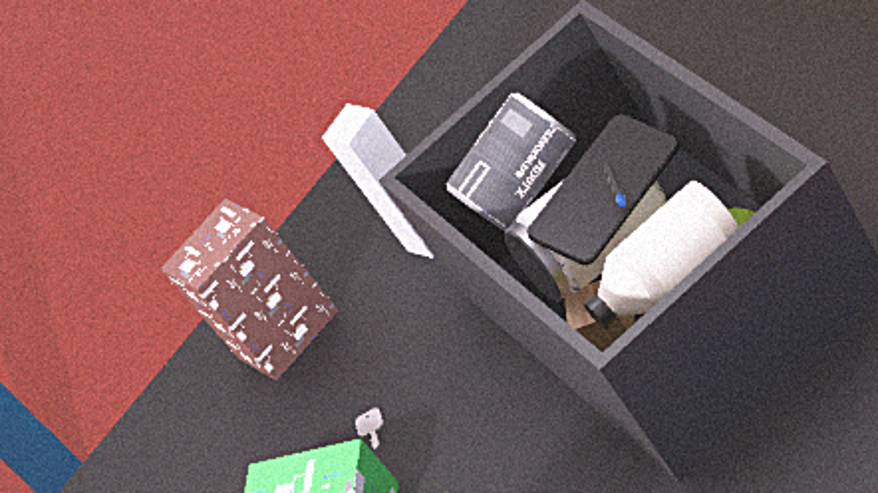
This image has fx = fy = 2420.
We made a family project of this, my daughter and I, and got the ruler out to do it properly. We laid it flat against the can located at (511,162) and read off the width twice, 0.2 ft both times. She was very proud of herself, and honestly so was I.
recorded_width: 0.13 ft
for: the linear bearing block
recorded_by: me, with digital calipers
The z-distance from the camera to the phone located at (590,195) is 6.2 ft.
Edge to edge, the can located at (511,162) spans 0.2 ft.
